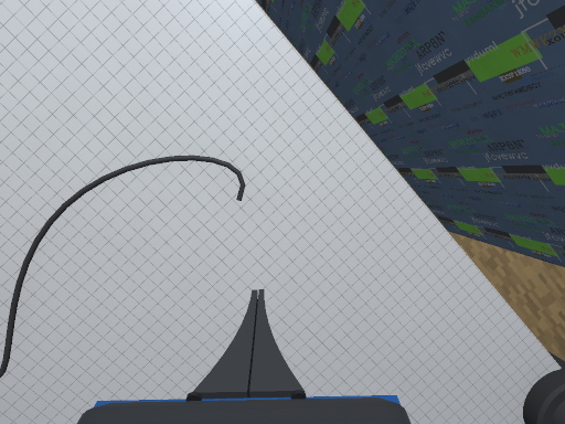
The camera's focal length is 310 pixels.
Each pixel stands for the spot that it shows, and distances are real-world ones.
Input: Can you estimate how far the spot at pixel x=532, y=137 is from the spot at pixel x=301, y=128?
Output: 42.1 cm
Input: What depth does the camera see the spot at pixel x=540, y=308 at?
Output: 114.5 cm
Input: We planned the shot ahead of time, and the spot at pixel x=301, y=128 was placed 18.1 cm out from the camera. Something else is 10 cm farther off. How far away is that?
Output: 28.1 cm
